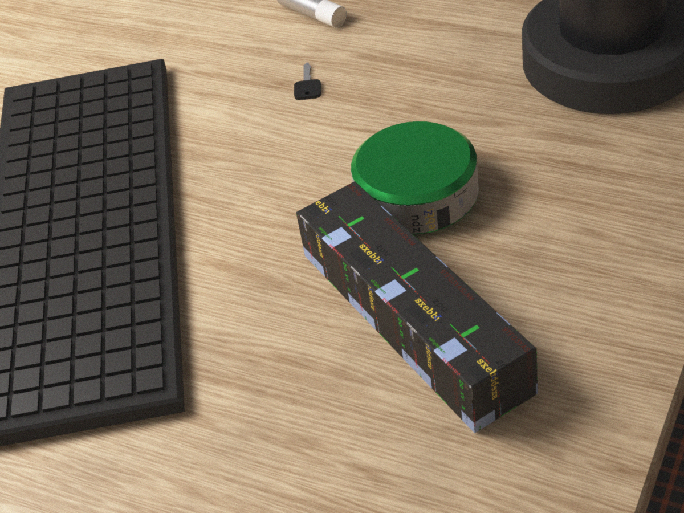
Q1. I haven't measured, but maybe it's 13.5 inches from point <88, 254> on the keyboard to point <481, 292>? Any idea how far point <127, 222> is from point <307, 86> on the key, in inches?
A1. 7.7 inches

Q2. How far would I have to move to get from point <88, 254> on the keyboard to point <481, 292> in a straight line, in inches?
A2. 10.4 inches

